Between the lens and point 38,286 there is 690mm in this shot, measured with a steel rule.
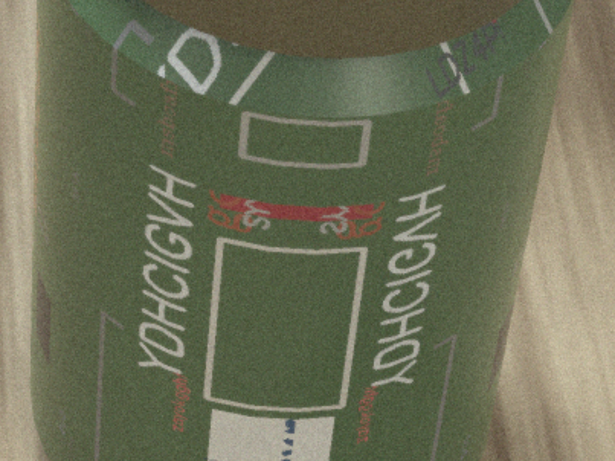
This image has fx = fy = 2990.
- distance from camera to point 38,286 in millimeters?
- From what you told me, 690mm.
